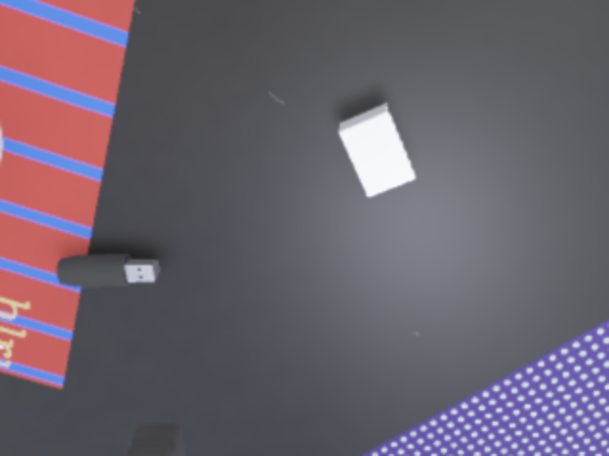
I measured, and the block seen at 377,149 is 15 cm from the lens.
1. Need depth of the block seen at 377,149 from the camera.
15 cm
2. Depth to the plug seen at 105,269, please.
approx. 17.4 cm
